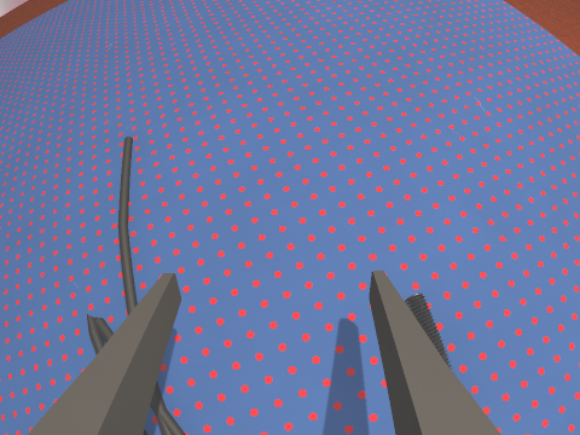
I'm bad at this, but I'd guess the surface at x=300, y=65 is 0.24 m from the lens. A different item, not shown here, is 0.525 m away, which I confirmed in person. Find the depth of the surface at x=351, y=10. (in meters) 0.262 m.
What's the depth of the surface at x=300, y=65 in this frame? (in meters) 0.225 m.
